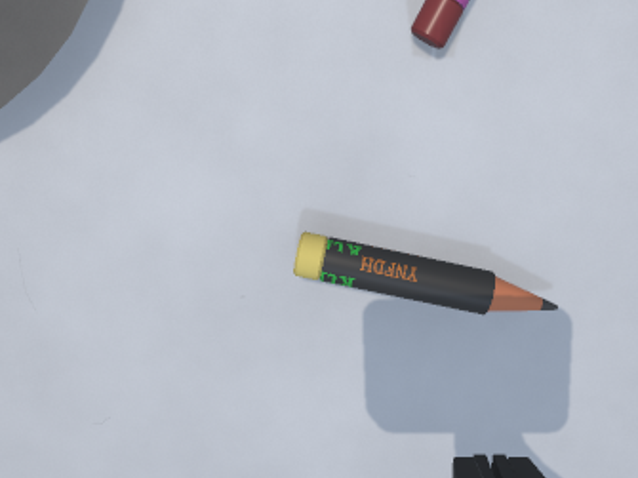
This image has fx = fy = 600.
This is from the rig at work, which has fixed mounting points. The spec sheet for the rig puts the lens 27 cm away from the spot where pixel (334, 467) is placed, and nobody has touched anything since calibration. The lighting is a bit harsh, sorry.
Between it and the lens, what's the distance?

27 cm.

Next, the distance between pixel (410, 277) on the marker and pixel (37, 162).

15.6 cm.

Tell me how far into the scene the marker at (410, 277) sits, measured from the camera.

23.1 cm.

